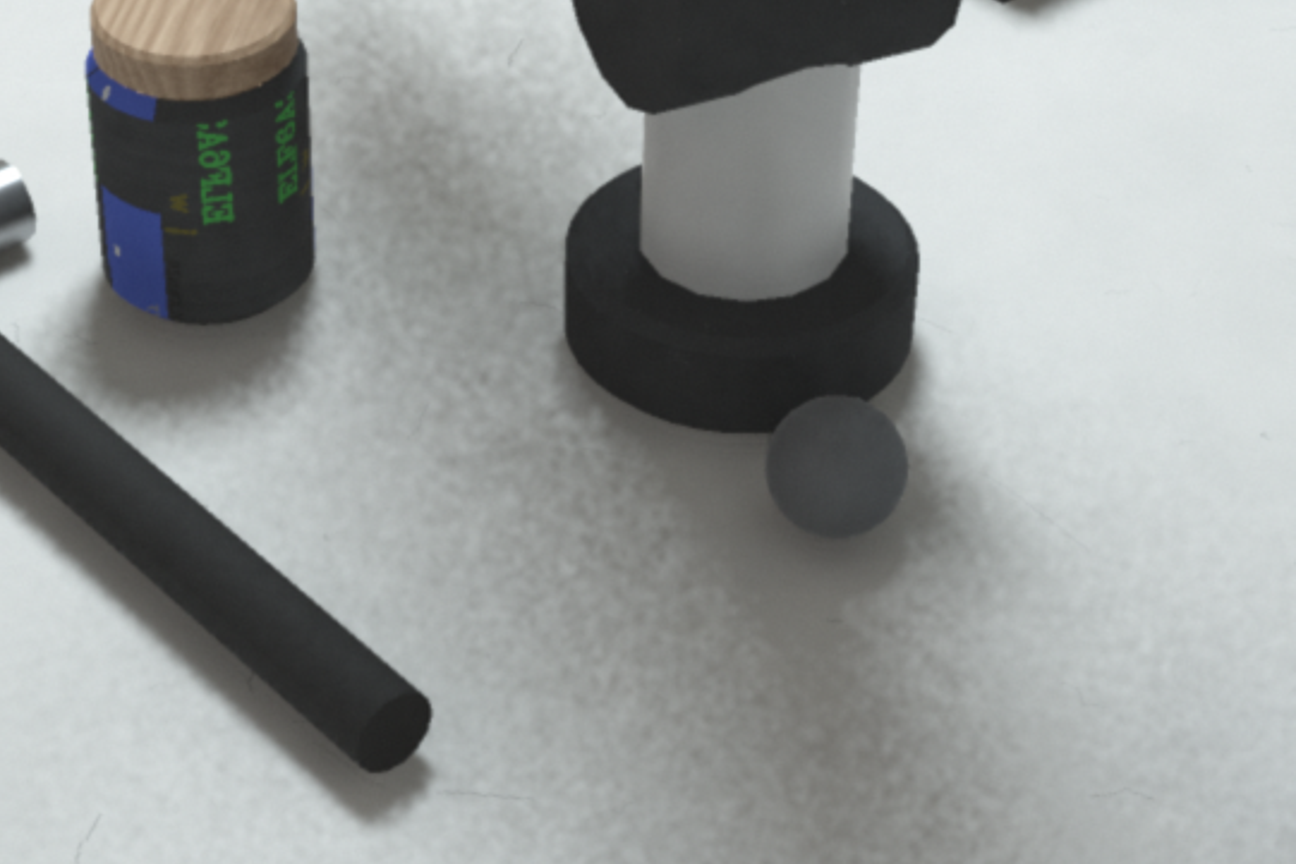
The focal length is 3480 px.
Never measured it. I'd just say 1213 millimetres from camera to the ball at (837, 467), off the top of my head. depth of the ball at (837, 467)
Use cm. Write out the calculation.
Actual span ≈ 3.9 cm
Opposite edges: (765, 466), (906, 466)
Apparent span = 906 - 765 = 141 px
Distance = focal length * actual span / apparent span = 3480 * 3.9 / 141 = 96.3 cm
